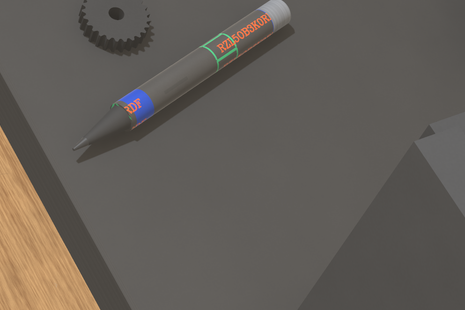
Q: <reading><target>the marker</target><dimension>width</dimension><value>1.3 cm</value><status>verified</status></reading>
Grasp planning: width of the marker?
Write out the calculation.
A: Real span ≈ 1.3 cm (your figure)
There's nothing to calculate: the width is 1.3 cm.
